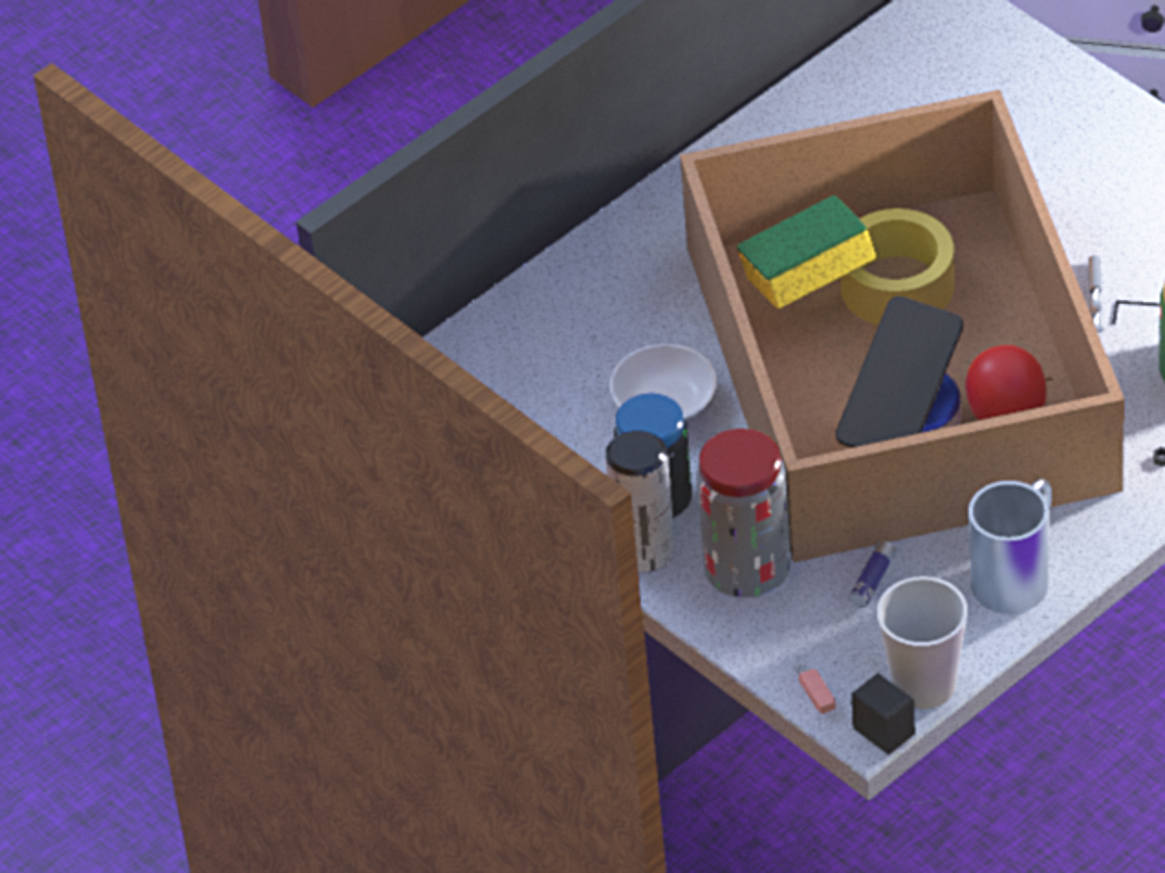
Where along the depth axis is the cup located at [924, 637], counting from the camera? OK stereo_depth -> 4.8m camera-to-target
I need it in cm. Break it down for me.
Depth ≈ 480.0 cm (your figure)
There's nothing to calculate: the depth is 480.0 cm.
